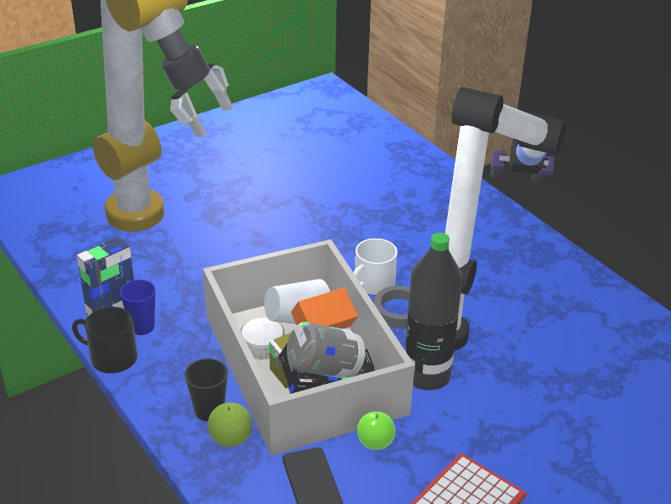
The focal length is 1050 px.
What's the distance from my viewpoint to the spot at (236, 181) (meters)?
The z-distance from the camera to the spot at (236, 181) is 2.42m.

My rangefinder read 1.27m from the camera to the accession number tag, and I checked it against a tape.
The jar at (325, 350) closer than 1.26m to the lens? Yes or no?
No

